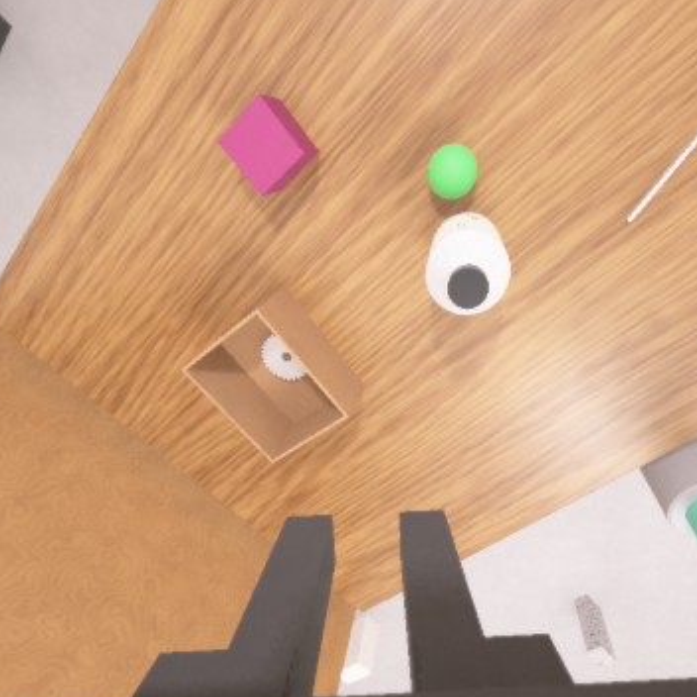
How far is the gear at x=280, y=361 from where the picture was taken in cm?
Around 55.5 centimeters
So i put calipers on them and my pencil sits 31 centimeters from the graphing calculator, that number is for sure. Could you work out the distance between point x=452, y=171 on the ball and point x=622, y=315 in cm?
Around 22.7 centimeters
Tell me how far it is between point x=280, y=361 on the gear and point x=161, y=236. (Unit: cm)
Around 17.5 centimeters
